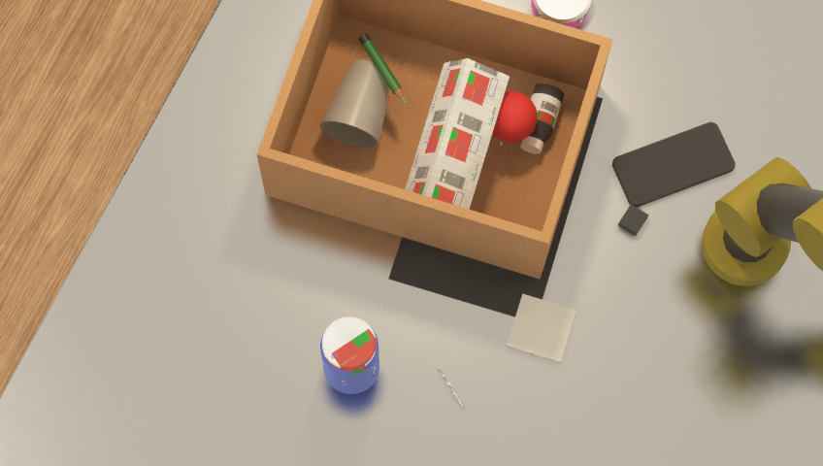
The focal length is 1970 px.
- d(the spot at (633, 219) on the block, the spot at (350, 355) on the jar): 0.46 meters
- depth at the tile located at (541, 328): 2.68 meters
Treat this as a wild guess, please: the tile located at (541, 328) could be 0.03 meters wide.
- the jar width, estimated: 0.07 meters
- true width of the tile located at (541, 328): 0.08 meters
